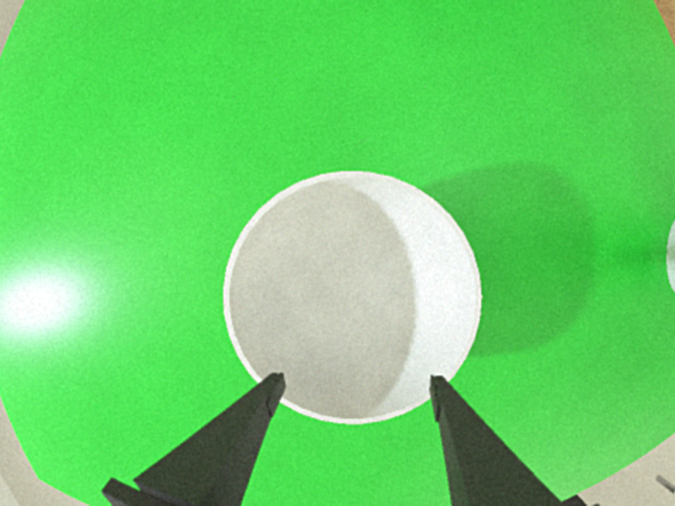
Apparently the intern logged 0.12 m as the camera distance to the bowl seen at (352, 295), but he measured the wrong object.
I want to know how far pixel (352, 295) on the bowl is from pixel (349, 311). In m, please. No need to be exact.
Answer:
approx. 0.01 m
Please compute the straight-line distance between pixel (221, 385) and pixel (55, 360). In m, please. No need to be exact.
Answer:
approx. 0.2 m
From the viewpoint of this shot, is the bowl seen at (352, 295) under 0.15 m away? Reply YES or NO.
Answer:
NO
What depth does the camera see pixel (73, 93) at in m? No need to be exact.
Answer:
approx. 0.2 m
